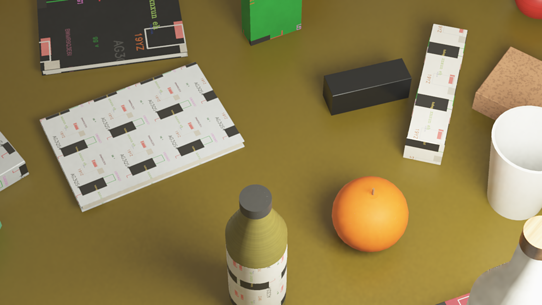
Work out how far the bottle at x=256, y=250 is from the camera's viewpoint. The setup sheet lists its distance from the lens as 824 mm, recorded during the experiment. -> 824 mm
